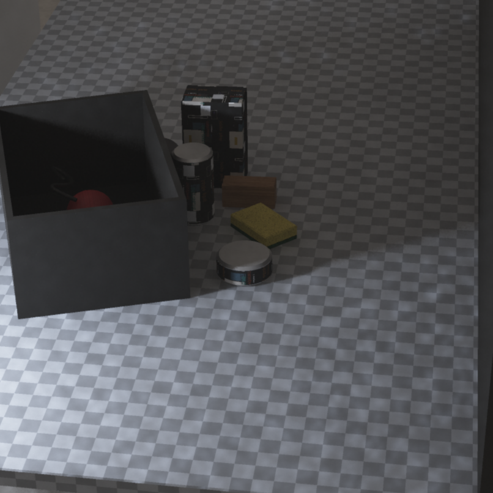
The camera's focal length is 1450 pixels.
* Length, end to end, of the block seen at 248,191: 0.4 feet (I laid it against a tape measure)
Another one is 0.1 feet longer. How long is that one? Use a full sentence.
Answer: It works out to 0.5 feet.
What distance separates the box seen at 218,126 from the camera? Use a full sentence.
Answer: The camera sees the box seen at 218,126 at a depth of 10.9 feet.
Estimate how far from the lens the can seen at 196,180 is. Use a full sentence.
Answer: The can seen at 196,180 sits 10.5 feet from the camera.
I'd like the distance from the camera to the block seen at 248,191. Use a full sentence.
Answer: The depth of the block seen at 248,191 is 10.8 feet.
